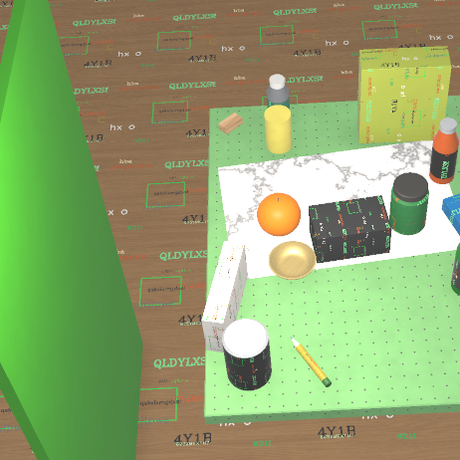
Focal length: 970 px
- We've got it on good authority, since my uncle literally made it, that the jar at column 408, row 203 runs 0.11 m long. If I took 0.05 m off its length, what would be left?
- 0.06 m
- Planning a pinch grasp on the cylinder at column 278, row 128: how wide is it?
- 0.05 m
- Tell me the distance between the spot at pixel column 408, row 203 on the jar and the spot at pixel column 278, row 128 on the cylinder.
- 0.3 m
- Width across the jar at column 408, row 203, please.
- 0.06 m
